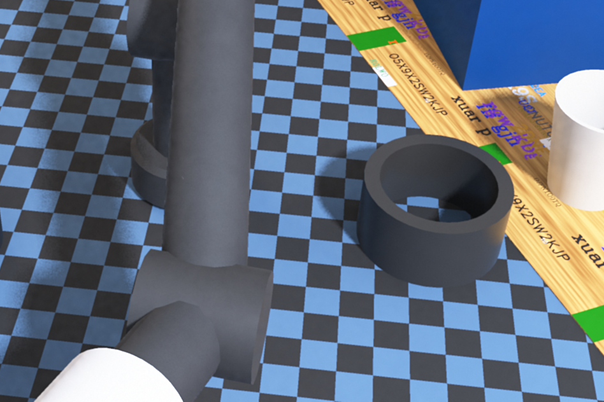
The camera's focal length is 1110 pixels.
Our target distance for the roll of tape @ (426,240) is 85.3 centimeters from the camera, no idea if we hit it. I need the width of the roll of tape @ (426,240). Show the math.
Depth ≈ 70.1 cm
Opposite edges: (360, 196), (506, 225)
Size in the image = √((506 - 360)² + (225 - 196)²) = 149 px
Real size = depth · size in the image / focal length = 70.1 · 149 / 1110 = 9.4 cm
